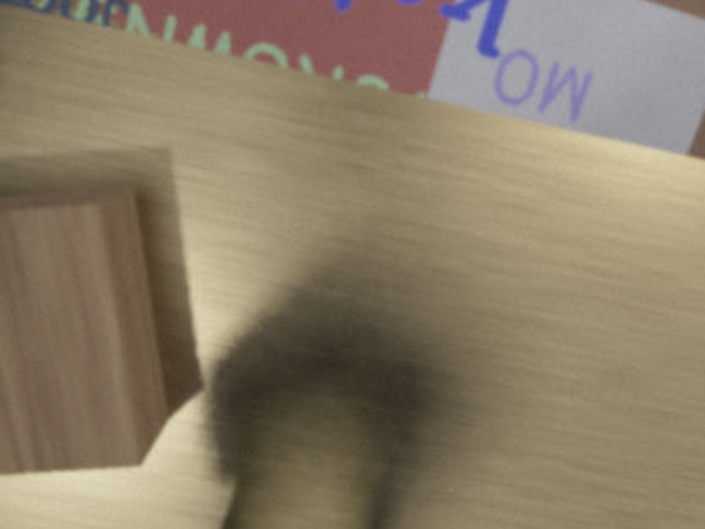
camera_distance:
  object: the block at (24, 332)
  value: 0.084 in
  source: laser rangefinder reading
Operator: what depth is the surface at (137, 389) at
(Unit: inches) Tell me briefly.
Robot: It's about 5.1 in away.
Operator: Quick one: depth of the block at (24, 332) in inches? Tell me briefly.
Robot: About 4.9 in, going by the photo. Is 0.084 in a typo?
